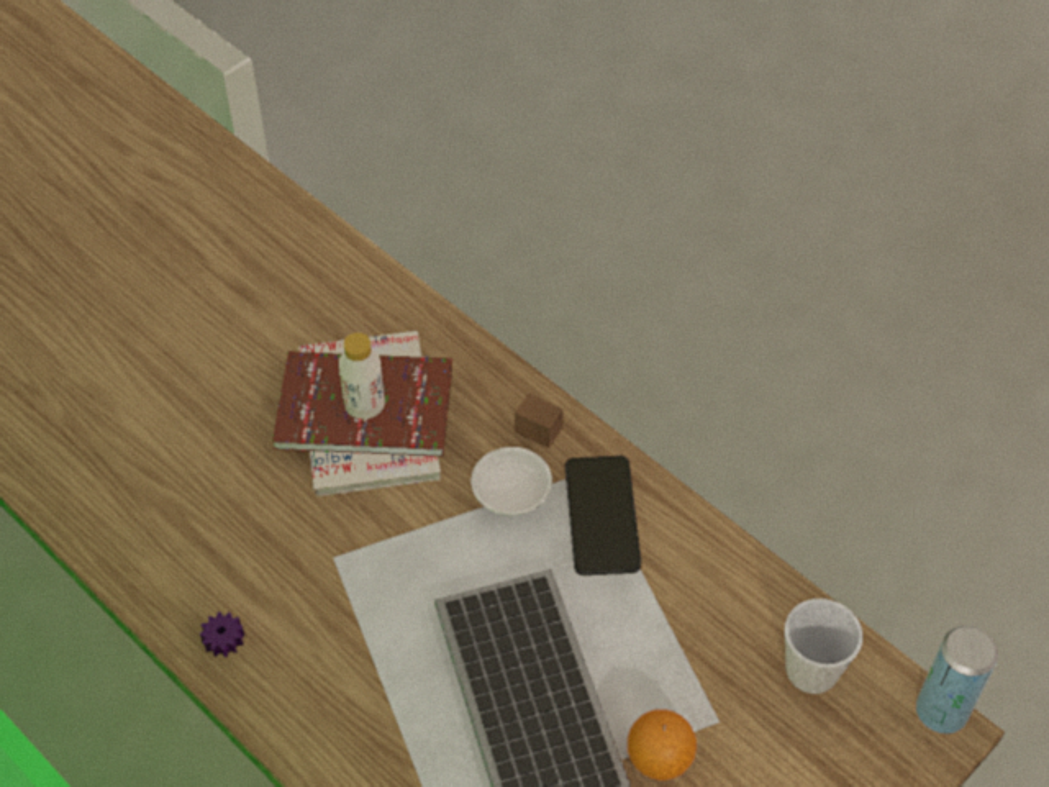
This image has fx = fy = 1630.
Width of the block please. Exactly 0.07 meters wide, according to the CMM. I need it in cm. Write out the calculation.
Real size ≈ 7.0 cm (your figure)
Answer: 7.0 cm
